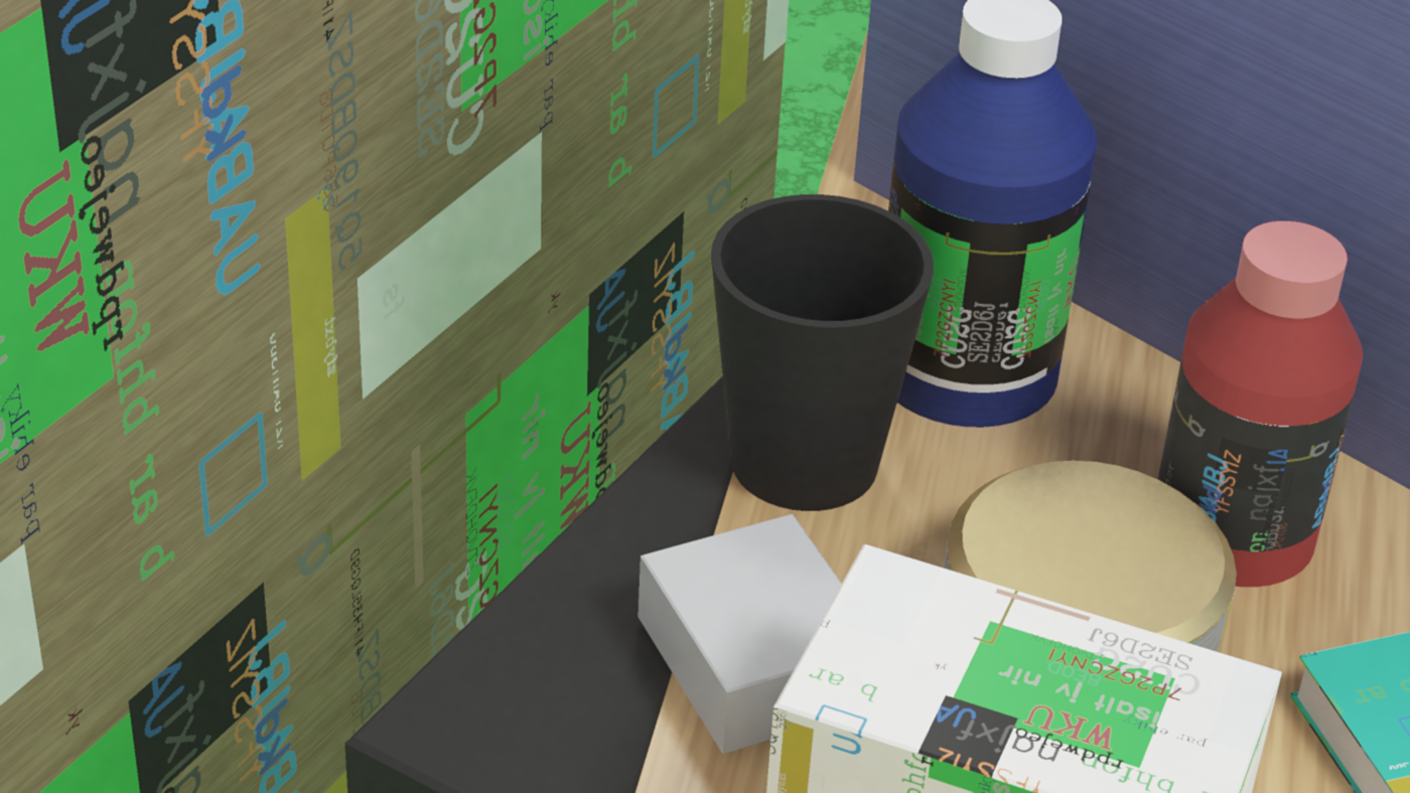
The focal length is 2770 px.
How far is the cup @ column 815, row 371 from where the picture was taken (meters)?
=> approximately 0.828 m
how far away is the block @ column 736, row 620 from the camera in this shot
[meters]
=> approximately 0.797 m
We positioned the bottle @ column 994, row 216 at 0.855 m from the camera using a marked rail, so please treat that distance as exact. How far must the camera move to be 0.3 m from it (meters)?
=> 0.555 m
